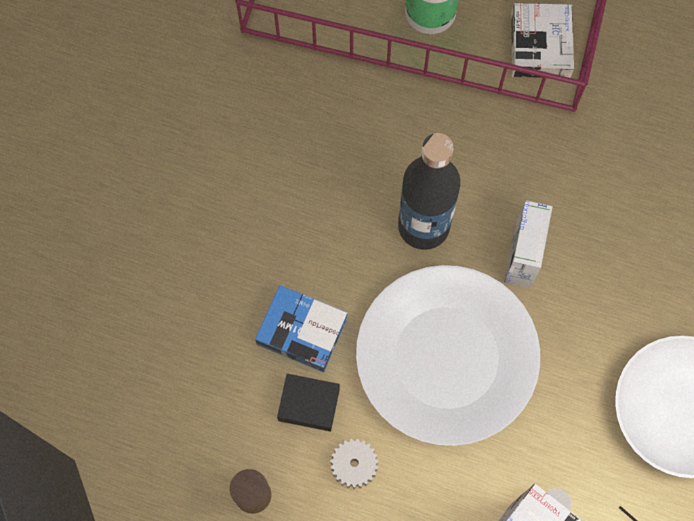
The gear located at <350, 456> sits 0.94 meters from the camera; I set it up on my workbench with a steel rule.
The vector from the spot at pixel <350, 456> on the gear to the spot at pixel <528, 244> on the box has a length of 0.21 meters.
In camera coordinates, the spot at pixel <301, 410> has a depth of 0.95 meters.
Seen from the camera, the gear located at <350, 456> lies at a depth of 0.94 meters.
